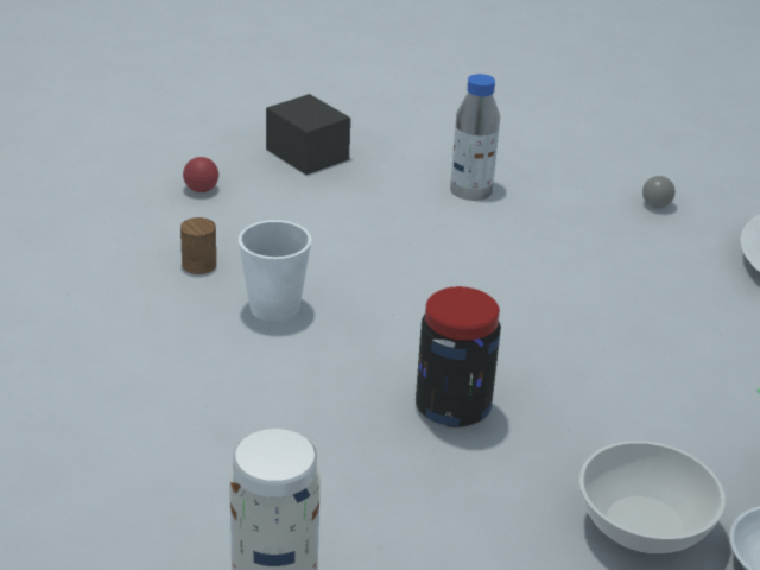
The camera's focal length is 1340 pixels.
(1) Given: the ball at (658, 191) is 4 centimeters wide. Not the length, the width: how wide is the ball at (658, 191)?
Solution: 4 centimeters wide.
